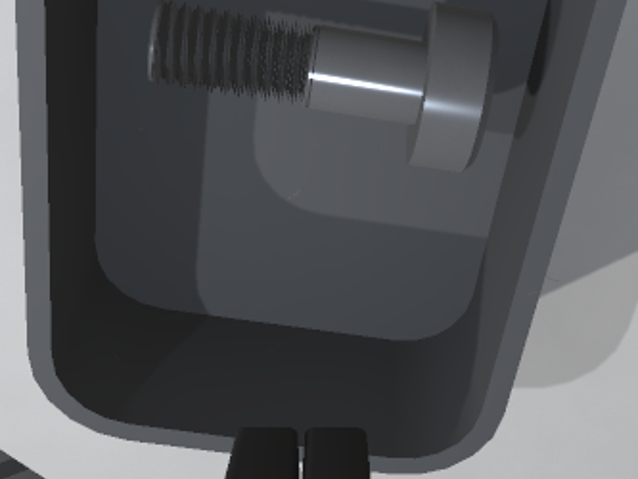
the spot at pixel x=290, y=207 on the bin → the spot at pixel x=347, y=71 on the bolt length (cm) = 6.3
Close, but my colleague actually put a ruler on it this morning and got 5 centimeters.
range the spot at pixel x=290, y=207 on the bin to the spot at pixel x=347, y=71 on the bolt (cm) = 5
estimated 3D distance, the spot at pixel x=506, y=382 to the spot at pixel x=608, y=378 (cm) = 6.2
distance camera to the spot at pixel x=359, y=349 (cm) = 26.8
